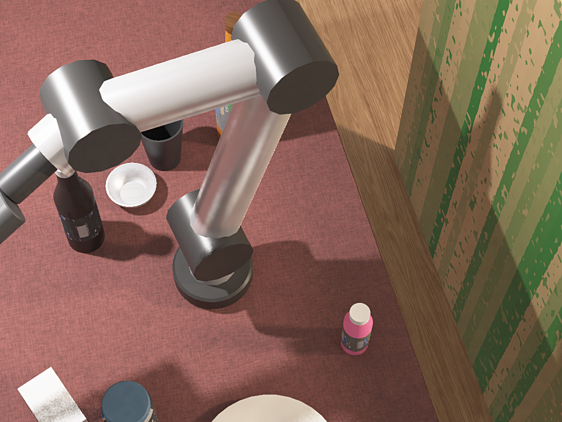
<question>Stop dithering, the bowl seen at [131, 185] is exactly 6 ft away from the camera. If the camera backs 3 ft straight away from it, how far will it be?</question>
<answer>9 ft.</answer>
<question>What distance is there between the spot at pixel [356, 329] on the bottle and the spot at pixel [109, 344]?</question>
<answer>~1.3 ft.</answer>
